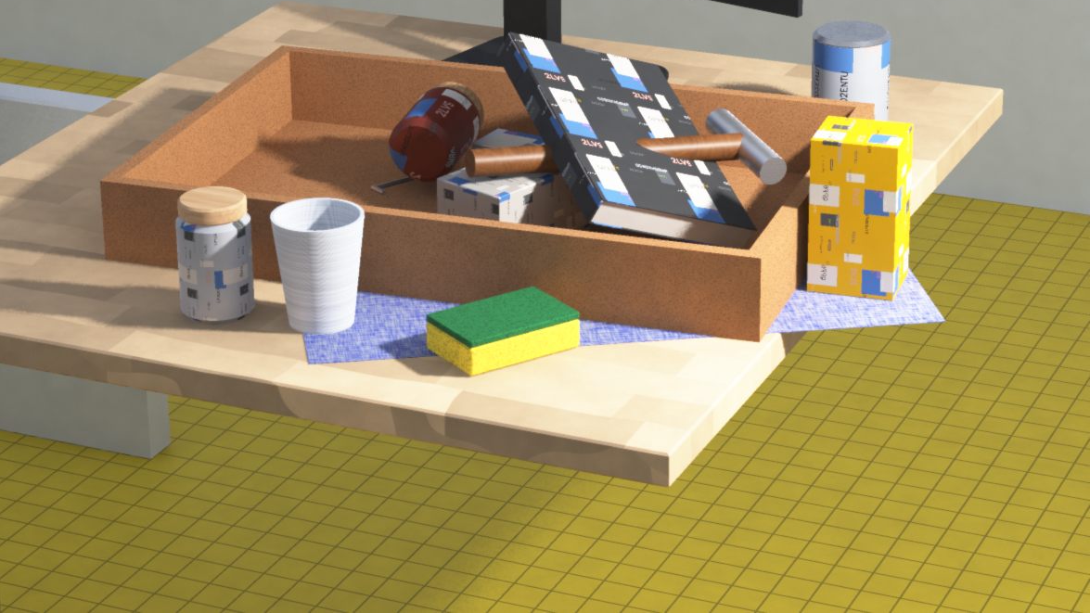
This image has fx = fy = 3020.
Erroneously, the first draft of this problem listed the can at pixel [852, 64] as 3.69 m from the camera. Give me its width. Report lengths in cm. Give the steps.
Depth ≈ 287.9 cm
Opposite edges: (812, 68), (889, 71)
Span in the image = √((889 − 812)² + (71 − 68)²) = 77 px
True span = depth × span in the image ÷ focal length = 287.9 × 77 ÷ 3020 = 7.3 cm
